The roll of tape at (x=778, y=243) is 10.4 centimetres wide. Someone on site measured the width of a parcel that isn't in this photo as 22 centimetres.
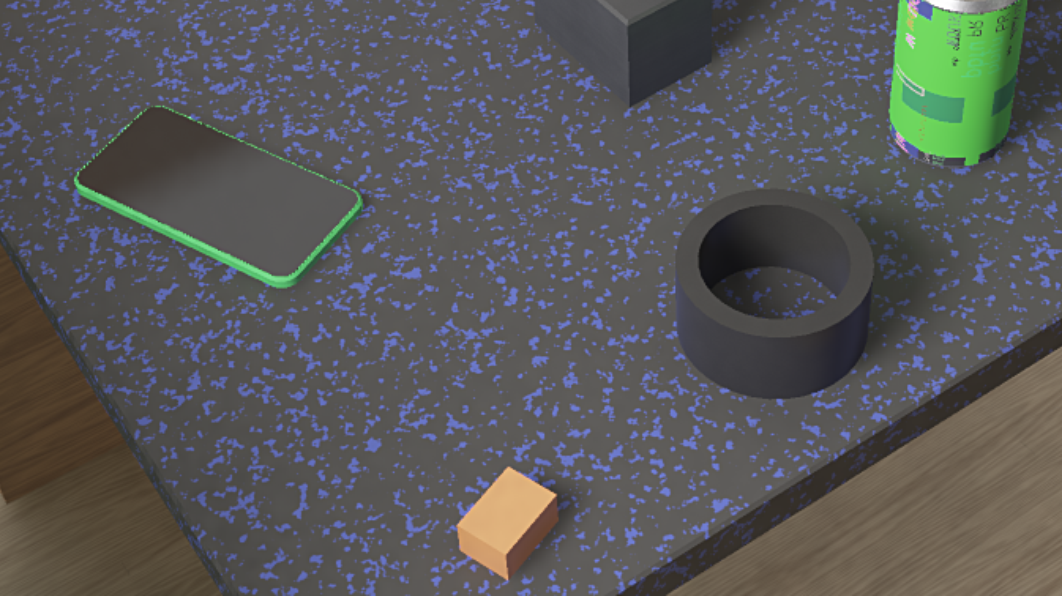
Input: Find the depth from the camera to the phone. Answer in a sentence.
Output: The camera sees the phone at a depth of 122.3 centimetres.
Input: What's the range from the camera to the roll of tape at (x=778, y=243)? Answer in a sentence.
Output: Seen from the camera, the roll of tape at (x=778, y=243) lies at a depth of 115.6 centimetres.
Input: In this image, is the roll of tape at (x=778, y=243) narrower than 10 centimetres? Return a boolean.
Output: false
